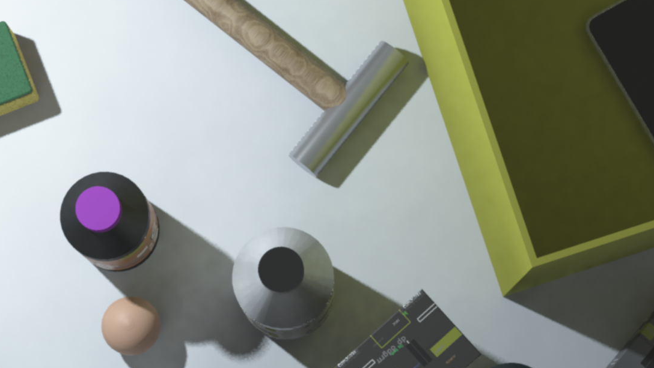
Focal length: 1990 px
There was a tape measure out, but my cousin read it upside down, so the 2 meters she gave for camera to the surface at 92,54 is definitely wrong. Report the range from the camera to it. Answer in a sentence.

The surface at 92,54 has a depth from the camera of 1.5 meters.

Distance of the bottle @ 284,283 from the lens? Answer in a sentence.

In camera coordinates, the bottle @ 284,283 has a depth of 1.29 meters.

